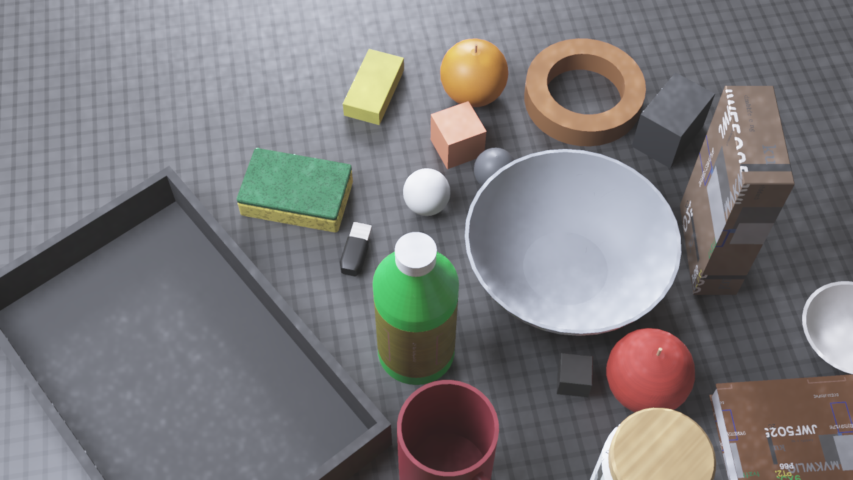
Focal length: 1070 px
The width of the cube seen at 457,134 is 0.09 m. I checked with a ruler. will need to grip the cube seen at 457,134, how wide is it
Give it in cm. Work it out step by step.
Actual span ≈ 9.0 cm (from the question)
Answer: 9.0 cm
